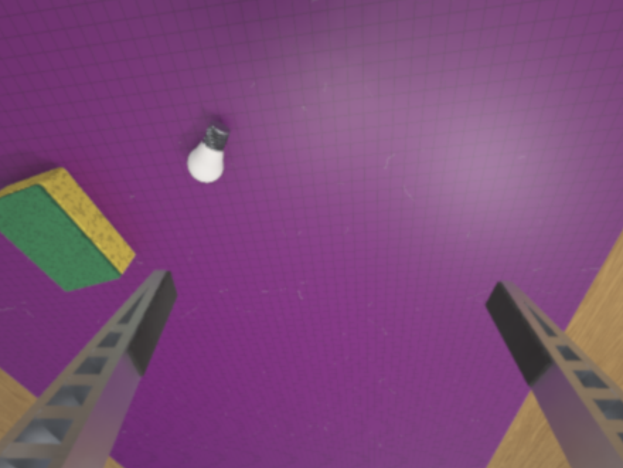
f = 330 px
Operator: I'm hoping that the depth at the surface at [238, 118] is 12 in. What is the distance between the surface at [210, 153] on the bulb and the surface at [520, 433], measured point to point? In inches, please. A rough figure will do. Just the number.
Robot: 102
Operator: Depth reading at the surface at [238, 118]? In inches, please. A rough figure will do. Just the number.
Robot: 11
